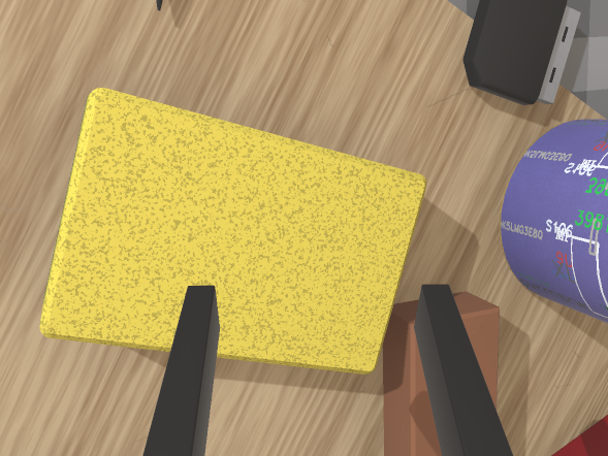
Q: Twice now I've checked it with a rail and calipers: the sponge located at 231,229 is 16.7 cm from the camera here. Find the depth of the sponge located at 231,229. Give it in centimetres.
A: It's 16.7 cm away.
